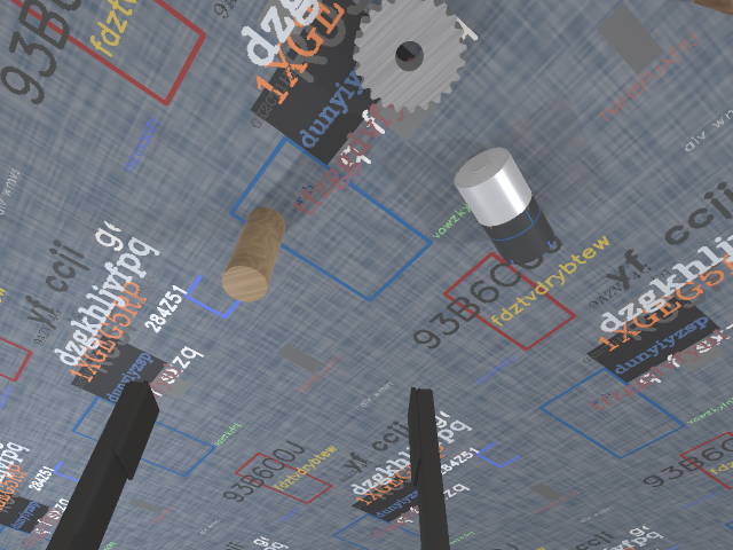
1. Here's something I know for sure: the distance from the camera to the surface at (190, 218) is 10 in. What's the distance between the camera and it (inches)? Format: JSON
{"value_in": 10}
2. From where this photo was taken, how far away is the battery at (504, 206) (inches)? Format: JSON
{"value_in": 8.5}
